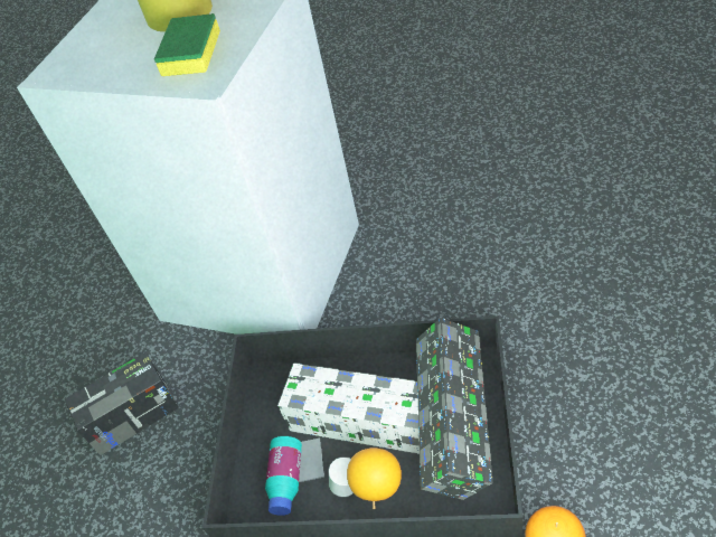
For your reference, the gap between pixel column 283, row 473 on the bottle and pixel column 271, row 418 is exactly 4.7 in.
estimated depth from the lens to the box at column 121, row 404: 39.2 in.
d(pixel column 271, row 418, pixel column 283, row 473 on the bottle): 4.7 in.
